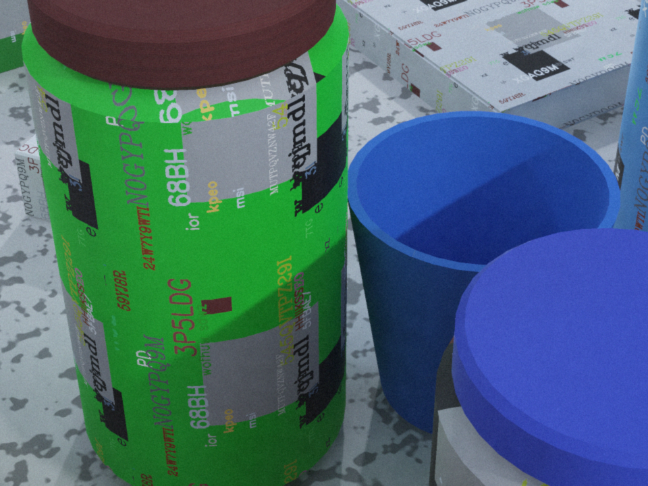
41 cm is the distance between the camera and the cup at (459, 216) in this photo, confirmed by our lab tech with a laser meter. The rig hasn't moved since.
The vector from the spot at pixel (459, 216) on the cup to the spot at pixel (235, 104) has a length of 13.8 cm.
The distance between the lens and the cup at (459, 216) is 41 cm.
